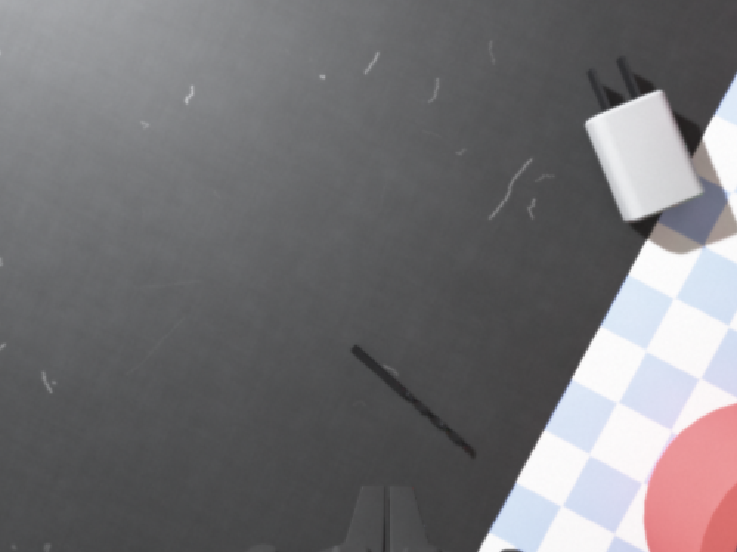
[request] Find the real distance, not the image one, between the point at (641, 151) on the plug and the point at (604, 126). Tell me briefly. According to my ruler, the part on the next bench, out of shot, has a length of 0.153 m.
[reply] Roughly 0.017 m.
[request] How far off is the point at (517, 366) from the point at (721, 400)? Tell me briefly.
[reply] Close to 0.084 m.
